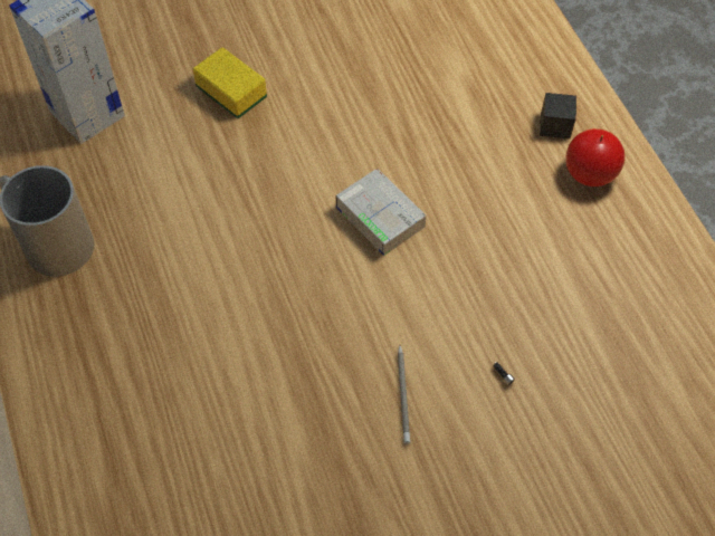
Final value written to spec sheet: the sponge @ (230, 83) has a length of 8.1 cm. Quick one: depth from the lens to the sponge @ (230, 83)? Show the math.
True span = 8.1 cm (as stated)
Edges: (203, 62), (256, 103)
Span in the image = √((256 − 203)² + (103 − 62)²) = 67 px
Focal length ≈ 1030 px
Distance = focal length × true span ÷ span in the image = 1030 × 8.1 ÷ 67 = 124.5 cm
